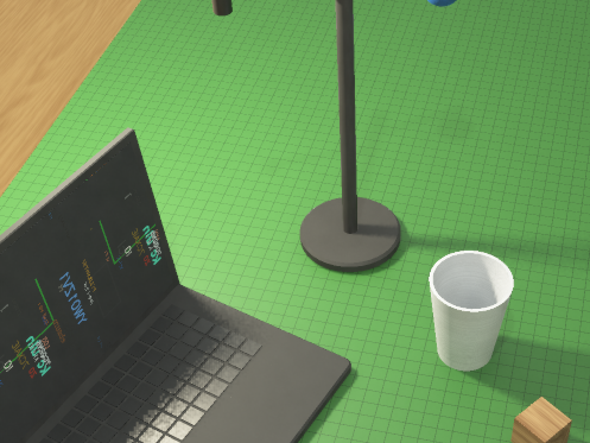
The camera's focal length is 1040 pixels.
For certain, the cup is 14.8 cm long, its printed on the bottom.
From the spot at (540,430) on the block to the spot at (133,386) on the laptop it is 48.8 cm.
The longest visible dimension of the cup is 14.8 cm.
